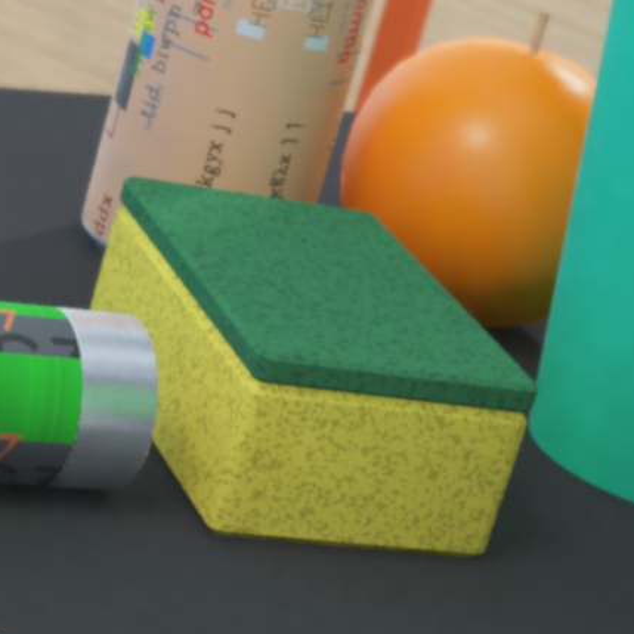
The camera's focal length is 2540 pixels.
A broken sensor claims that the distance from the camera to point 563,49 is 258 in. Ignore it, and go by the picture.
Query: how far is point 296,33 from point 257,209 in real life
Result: 2 in.
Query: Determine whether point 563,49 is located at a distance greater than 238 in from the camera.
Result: No.
